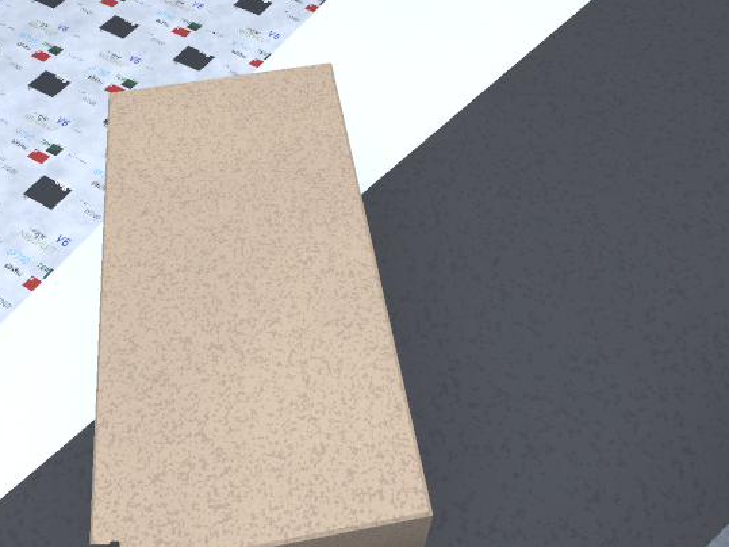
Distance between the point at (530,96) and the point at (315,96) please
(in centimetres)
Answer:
9.6
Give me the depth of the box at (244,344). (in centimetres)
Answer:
14.4
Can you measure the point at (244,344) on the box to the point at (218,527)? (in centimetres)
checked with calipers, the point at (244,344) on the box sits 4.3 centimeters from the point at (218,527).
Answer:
4.3
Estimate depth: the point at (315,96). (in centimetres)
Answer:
20.4
